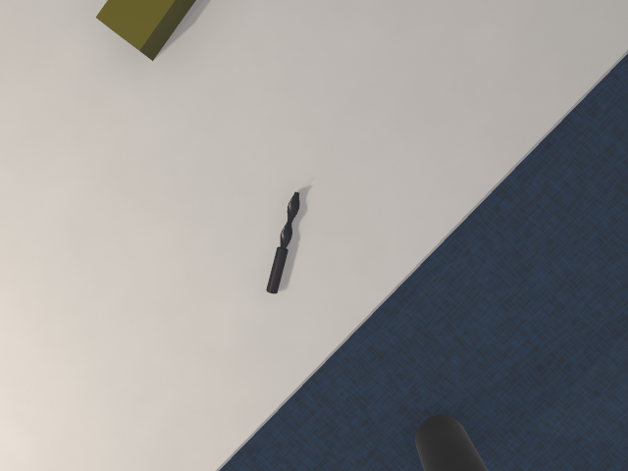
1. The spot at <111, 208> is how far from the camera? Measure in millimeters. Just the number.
431
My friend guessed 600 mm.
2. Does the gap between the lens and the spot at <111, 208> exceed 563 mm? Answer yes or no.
No.
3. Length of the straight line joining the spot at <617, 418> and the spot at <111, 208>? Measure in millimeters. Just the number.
981
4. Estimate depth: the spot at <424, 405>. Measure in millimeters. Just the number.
1089
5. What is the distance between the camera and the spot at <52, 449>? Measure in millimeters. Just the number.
440
